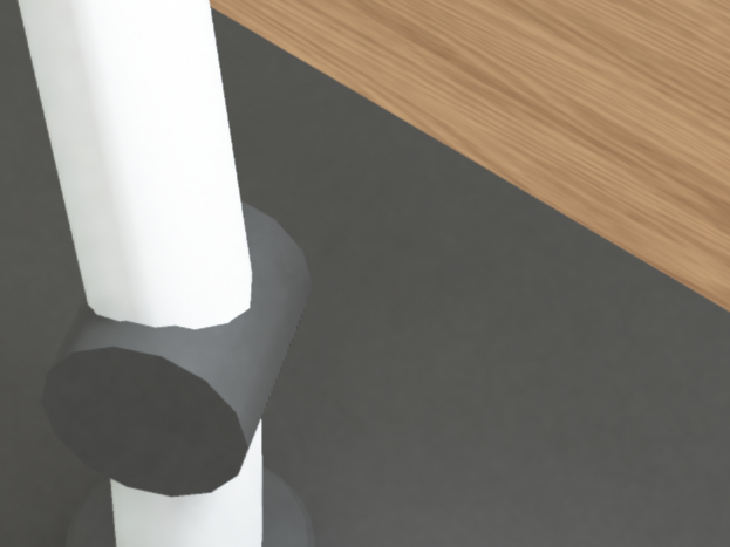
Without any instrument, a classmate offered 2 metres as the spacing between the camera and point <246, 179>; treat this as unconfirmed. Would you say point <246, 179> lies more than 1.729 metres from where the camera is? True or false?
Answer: false
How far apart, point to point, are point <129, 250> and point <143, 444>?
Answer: 0.114 metres
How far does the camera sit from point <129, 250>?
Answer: 0.997 metres
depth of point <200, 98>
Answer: 0.961 metres
